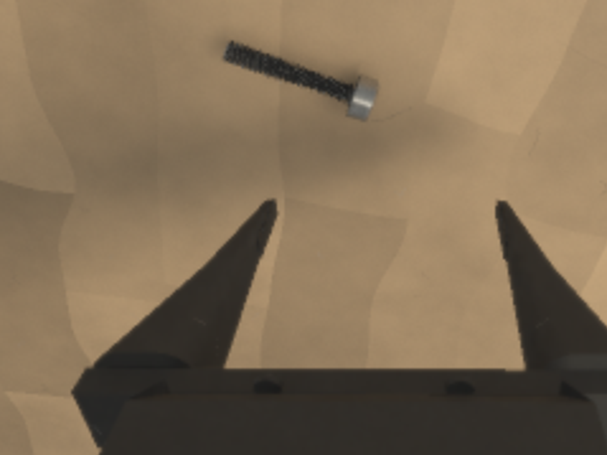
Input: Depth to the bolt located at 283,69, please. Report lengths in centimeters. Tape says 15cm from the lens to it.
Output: 15cm
